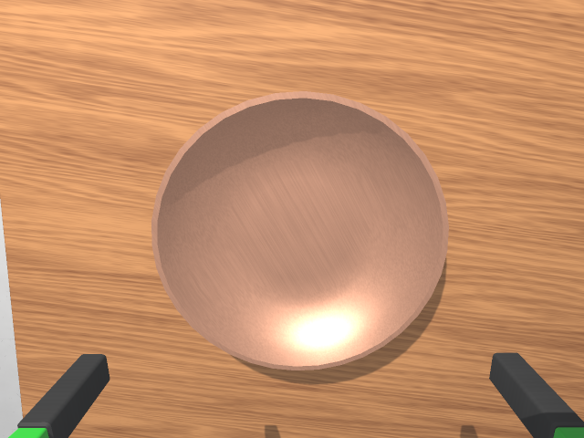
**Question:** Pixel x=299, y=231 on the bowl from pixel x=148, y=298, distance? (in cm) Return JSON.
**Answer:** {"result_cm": 11}

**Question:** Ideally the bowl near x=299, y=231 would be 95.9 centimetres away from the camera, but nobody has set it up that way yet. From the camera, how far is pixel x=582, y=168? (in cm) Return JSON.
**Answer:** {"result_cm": 20.9}

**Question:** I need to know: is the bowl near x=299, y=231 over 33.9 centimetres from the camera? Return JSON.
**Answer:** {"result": false}

